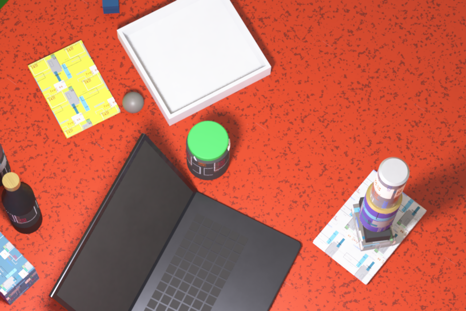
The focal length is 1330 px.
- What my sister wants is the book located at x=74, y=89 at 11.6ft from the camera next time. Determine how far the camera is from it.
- 8.7ft
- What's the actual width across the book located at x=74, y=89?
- 0.4ft
